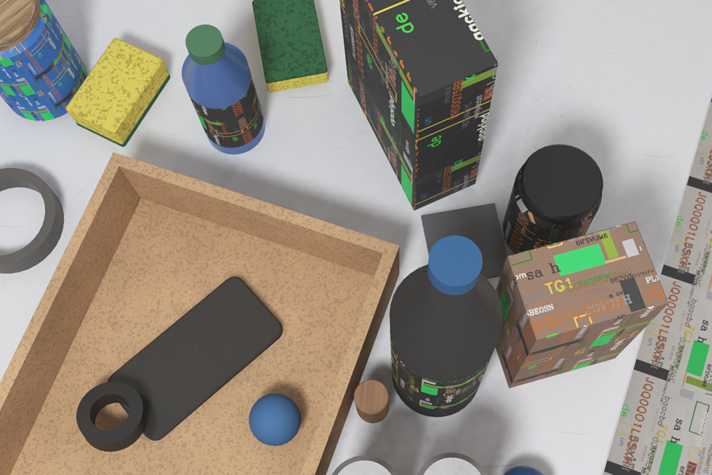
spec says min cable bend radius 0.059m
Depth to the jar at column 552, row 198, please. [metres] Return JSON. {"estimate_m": 0.732}
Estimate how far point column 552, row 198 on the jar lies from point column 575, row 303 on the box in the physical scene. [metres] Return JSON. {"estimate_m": 0.118}
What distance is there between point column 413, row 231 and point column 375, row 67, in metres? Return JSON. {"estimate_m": 0.167}
